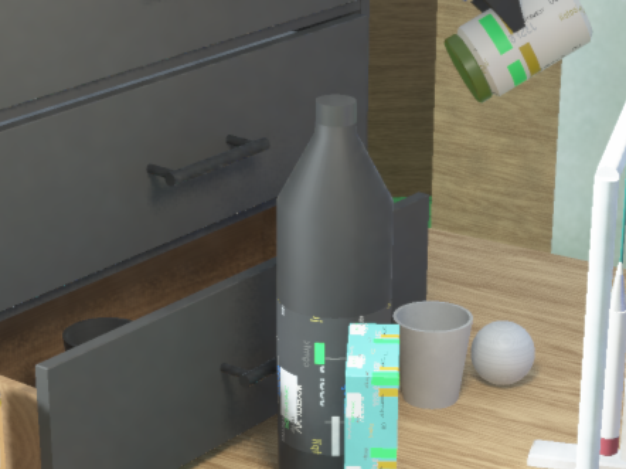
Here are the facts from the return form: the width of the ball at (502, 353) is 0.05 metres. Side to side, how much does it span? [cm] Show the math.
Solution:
Real span ~ 5.0 cm, as given
Answer: 5.0 cm
